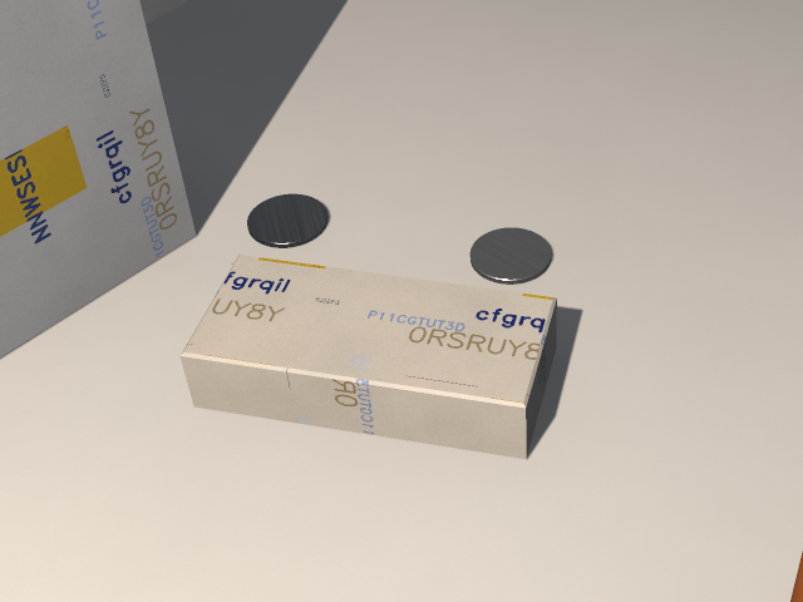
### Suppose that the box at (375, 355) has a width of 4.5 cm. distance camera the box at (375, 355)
The depth is 31.8 cm.

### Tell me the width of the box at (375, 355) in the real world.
4.5 cm

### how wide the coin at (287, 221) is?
2.5 cm

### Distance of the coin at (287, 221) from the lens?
38.9 cm from the camera.

